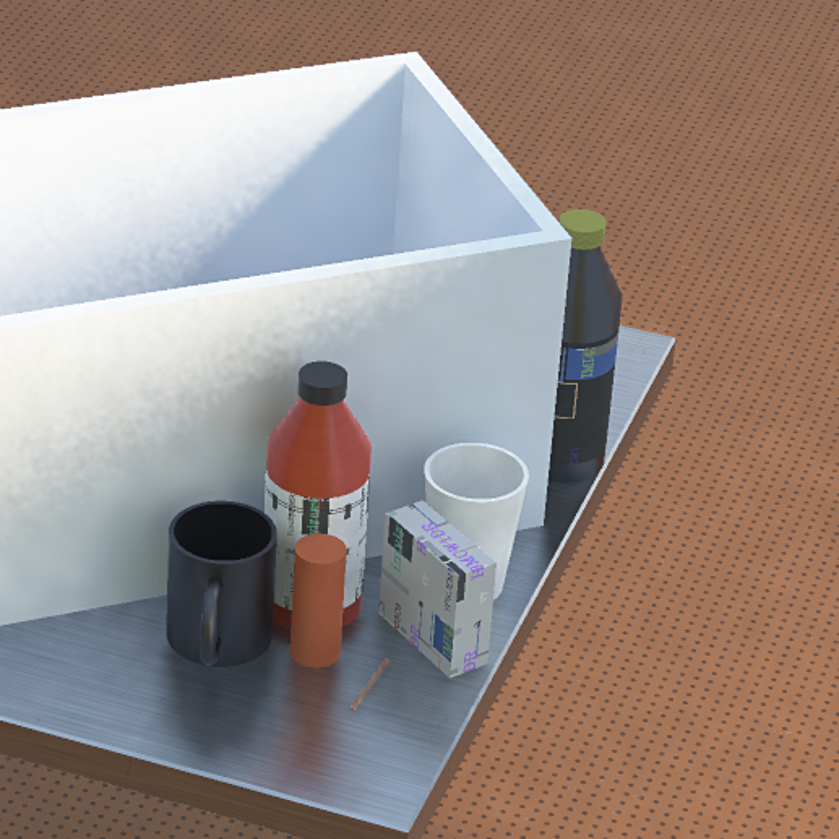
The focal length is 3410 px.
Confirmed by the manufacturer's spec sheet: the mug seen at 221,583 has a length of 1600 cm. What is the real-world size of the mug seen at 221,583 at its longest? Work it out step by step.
1600 cm can't be right, so I'll go by the picture.
Depth ≈ 212.1 cm
Edges: (217, 666), (224, 502)
Size in the image = sqrt((224 - 217)^2 + (666 - 502)^2) = 164 px
Real size = depth * size in the image / focal length = 212.1 * 164 / 3410 = 10.2 cm
